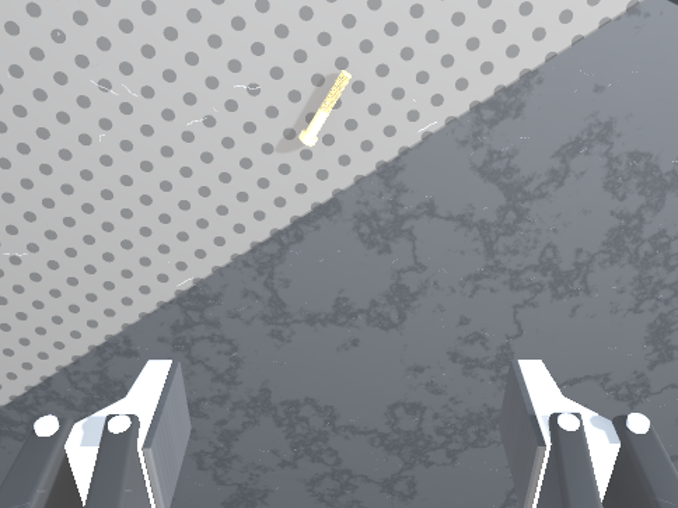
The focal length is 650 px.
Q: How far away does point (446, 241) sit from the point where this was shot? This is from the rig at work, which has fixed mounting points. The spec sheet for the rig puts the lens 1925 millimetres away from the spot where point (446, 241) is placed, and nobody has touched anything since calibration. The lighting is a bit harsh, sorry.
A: 1925 millimetres
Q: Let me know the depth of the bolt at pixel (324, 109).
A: 439 millimetres
